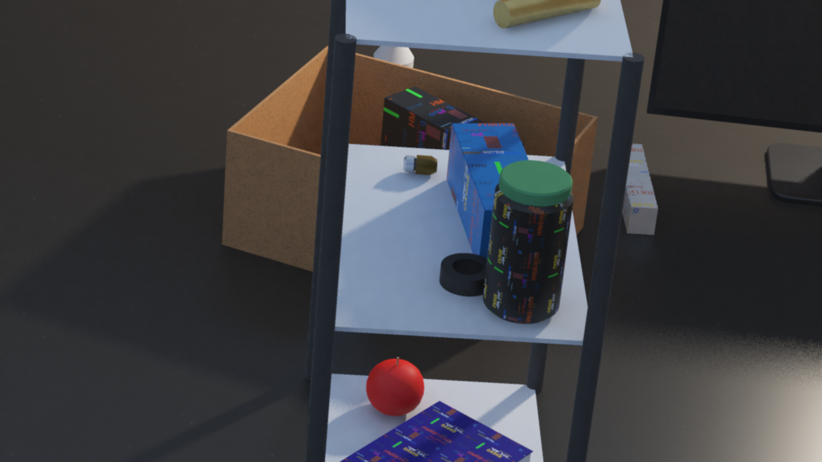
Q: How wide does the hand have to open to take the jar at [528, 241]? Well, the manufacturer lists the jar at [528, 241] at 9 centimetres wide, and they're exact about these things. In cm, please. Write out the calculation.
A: Real span ≈ 9.0 cm (given)
Answer: 9.0 cm
